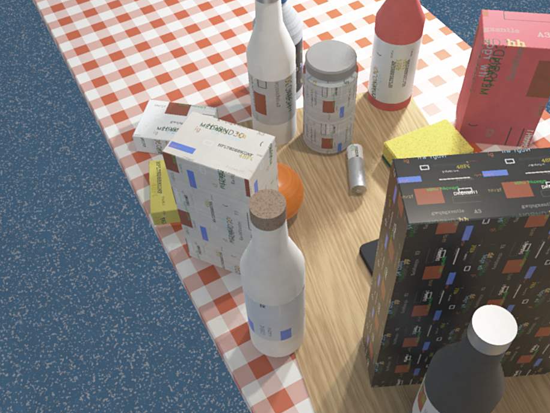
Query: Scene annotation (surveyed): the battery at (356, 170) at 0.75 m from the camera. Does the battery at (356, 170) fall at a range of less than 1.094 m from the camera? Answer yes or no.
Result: Yes
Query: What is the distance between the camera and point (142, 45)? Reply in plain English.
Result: 0.94 m.
